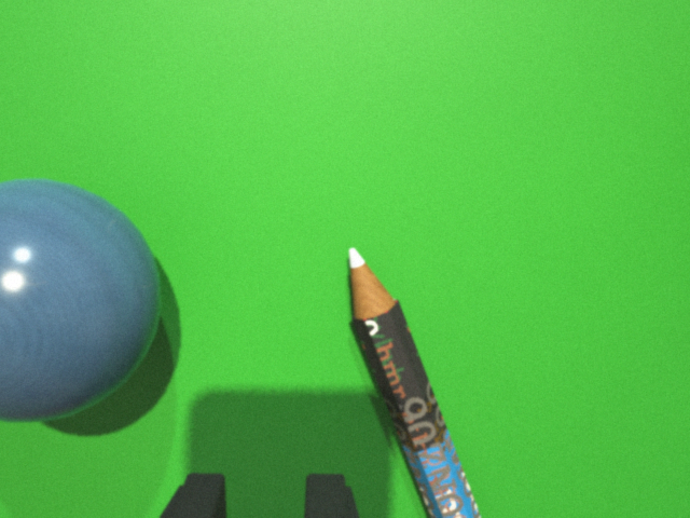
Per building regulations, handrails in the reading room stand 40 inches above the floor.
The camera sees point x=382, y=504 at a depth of 6 inches.
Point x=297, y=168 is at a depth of 5 inches.
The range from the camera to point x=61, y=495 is 5 inches.
